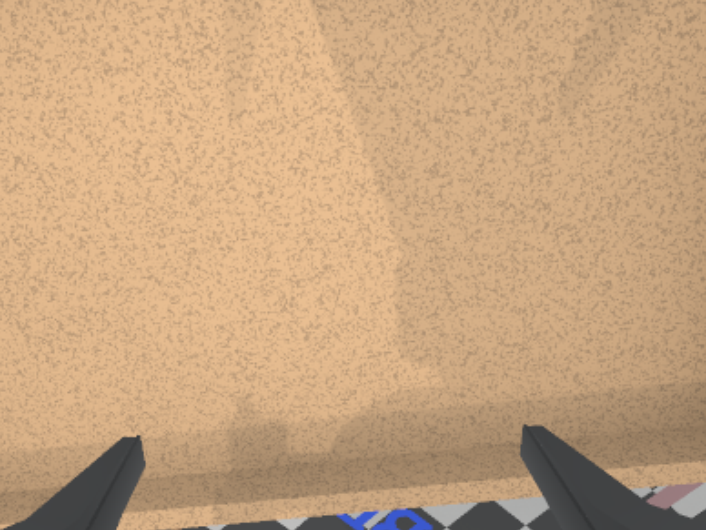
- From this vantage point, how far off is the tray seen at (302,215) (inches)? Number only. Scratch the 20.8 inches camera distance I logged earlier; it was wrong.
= 5.5
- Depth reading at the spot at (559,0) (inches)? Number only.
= 5
